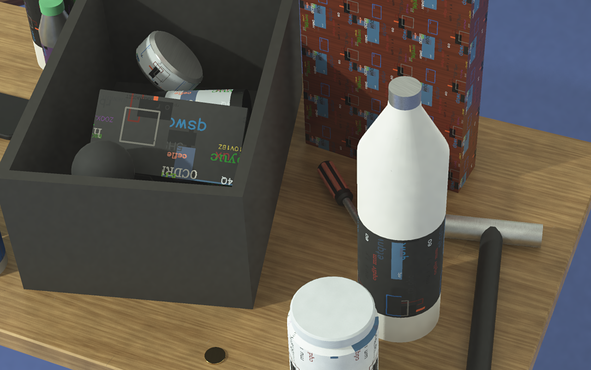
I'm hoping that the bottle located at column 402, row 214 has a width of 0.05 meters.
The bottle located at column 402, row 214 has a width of 0.09 meters.
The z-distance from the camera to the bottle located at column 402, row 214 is 1.2 meters.
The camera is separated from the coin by 1.32 meters.
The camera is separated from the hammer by 1.36 meters.
